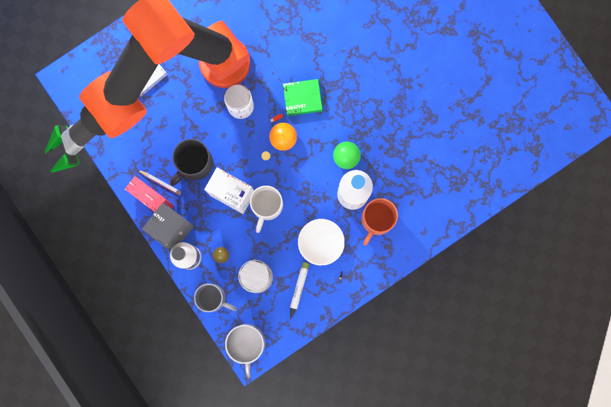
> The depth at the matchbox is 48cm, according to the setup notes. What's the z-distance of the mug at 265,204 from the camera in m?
approximately 2.78 metres
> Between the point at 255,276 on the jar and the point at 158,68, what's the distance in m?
approximately 0.58 metres
